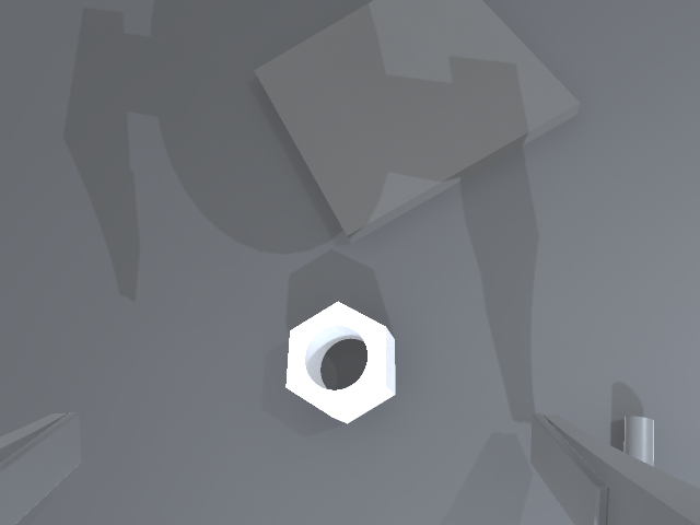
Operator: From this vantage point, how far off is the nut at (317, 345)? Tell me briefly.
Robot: I'd estimate 14.5 cm.
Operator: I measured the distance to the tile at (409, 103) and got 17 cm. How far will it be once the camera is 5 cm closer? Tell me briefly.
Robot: Going by the figure you gave, it's 12 cm.
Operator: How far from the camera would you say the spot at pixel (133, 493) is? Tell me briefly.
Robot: 15 cm from the camera.
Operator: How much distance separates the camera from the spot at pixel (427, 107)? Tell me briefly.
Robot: 16.8 cm from the camera.
